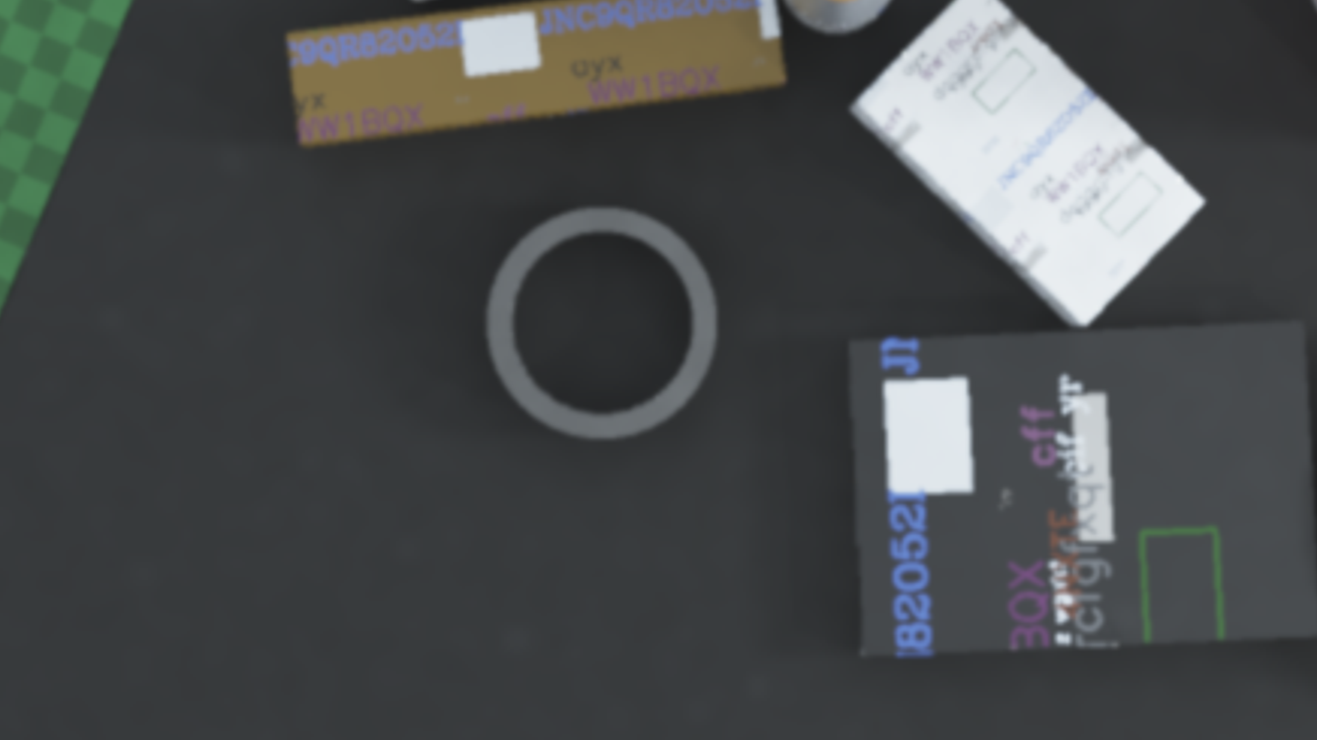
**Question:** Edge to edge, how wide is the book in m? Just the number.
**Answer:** 0.13

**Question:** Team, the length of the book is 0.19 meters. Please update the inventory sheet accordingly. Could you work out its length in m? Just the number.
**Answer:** 0.19

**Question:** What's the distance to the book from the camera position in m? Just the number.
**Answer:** 1.99

